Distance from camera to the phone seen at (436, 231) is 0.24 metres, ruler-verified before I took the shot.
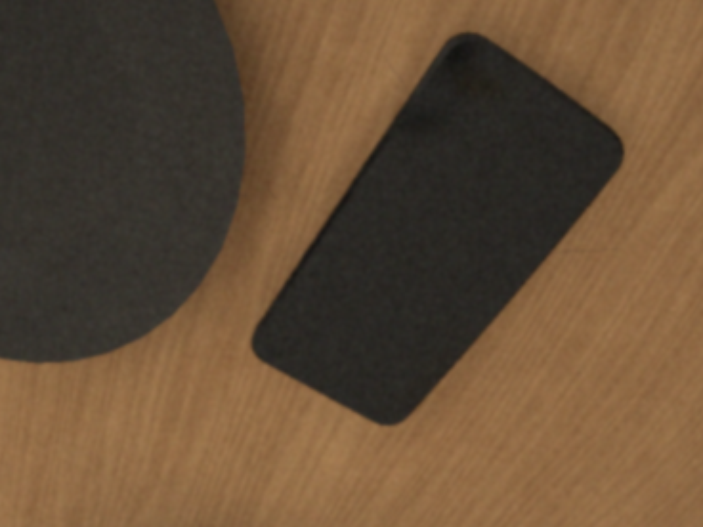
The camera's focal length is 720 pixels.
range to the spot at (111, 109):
0.23 metres.
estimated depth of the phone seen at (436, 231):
0.24 metres.
